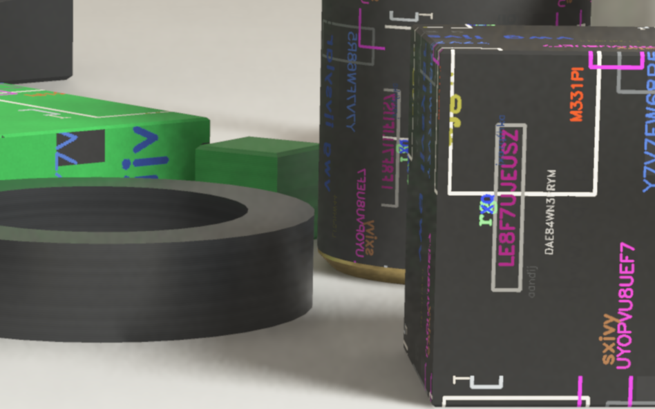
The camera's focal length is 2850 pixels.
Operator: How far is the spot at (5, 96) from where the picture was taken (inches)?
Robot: 34.6
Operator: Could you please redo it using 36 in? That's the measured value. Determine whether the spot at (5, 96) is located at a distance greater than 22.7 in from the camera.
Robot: Yep.
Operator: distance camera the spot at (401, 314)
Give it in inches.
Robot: 29.7
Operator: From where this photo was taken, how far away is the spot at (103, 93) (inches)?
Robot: 48.8
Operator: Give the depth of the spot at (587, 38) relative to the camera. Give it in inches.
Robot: 26.1
